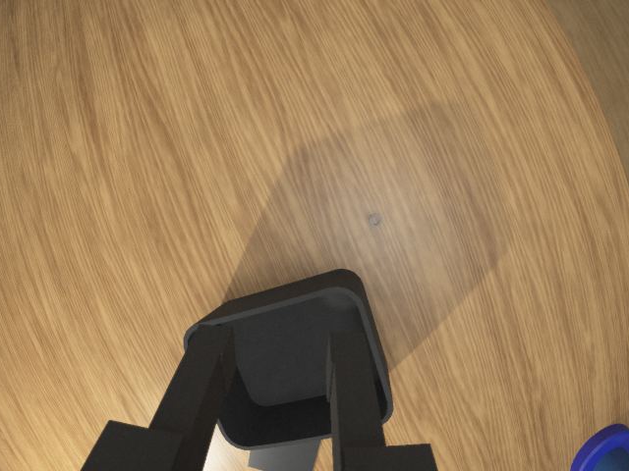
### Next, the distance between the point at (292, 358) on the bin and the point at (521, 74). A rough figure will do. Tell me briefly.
Just about 32 cm.

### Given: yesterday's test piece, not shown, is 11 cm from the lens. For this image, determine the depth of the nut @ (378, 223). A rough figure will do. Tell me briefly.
Maybe 28 cm.

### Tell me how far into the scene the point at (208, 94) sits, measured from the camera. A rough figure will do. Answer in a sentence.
I'd say 30 cm.

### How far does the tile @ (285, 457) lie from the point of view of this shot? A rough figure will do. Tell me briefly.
Estimated at 31 cm.

